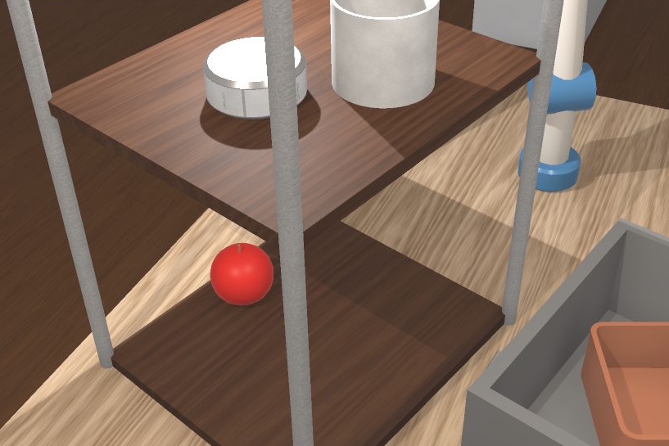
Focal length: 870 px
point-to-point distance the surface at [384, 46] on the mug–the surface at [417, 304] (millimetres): 390
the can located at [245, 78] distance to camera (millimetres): 688
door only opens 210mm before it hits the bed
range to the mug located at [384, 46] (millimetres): 680
